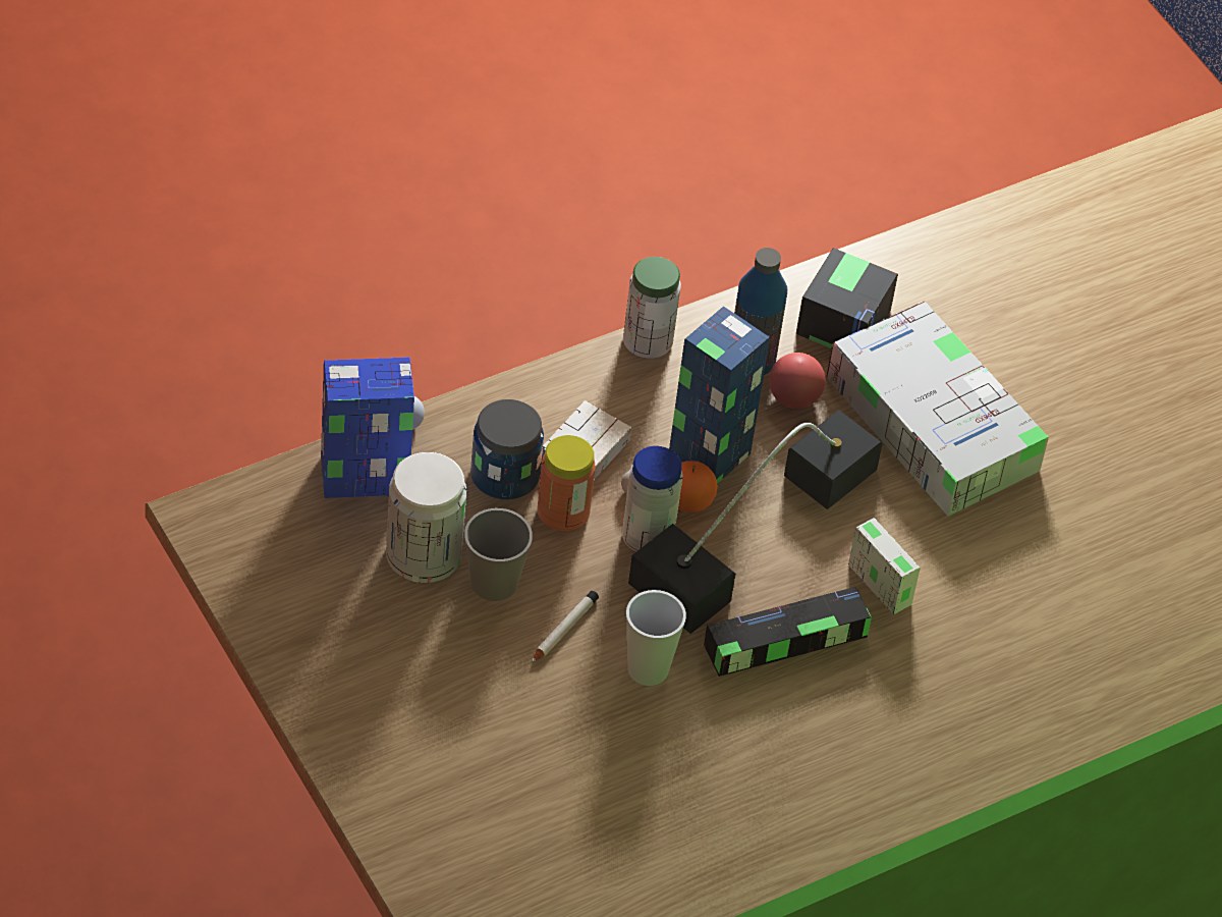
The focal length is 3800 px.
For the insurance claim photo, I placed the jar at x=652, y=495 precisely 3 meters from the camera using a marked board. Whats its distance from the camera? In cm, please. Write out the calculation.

Distance = 300.0 cm (from the question)
So the depth is 300.0 cm.
